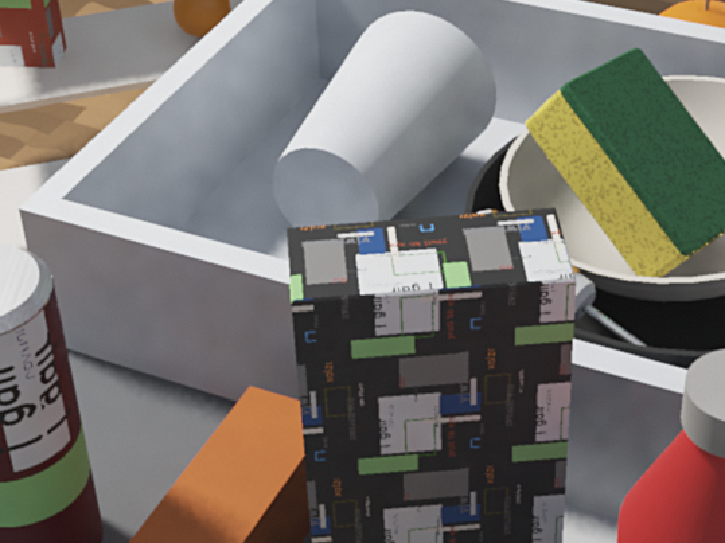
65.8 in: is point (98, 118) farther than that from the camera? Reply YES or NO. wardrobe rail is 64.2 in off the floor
YES

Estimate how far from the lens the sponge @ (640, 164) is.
approximately 27.1 in

